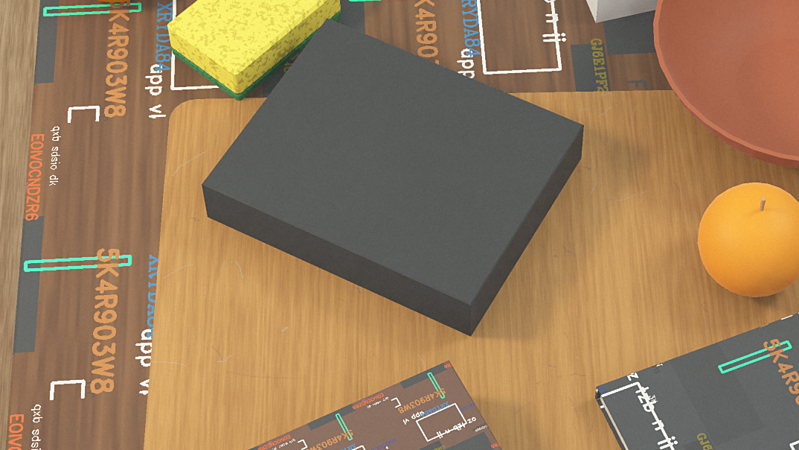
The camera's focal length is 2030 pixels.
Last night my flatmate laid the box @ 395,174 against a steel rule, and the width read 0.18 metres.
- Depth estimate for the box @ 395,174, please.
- The depth is 1.174 metres.
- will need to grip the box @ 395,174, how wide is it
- 0.18 metres
